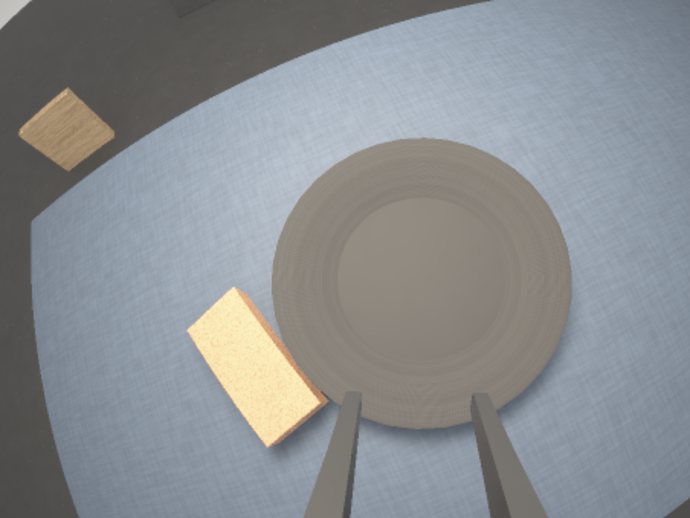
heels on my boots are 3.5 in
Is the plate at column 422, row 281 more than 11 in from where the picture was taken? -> Yes.
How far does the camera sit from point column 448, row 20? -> ~17.2 in.
